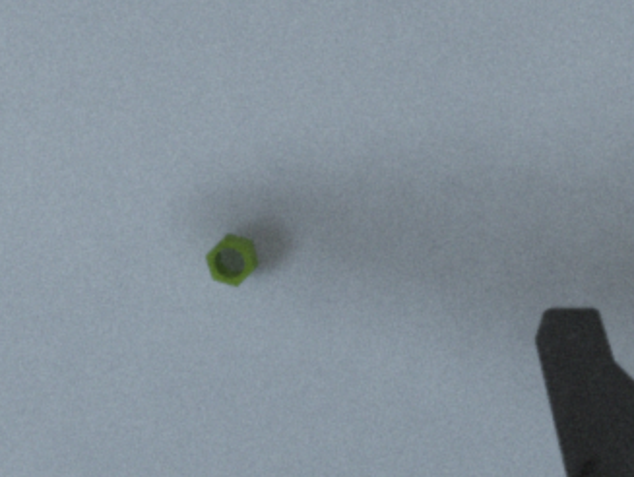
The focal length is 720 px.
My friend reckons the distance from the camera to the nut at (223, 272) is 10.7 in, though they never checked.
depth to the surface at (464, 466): 6.4 in.
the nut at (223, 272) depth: 6.1 in.
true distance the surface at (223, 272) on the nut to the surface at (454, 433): 2.5 in.
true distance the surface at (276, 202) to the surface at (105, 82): 1.8 in.
